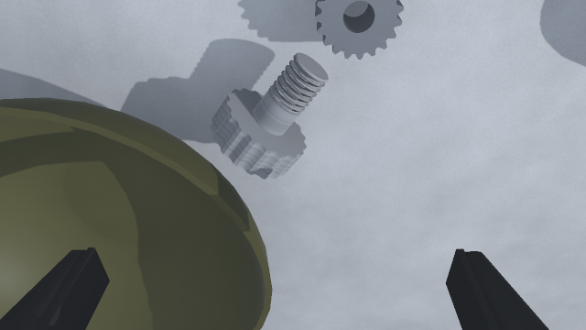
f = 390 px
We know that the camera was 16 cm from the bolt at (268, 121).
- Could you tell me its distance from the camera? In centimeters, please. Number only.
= 16
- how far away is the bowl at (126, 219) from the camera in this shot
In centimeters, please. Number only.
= 23.3
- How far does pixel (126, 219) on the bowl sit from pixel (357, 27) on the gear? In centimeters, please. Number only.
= 17.2
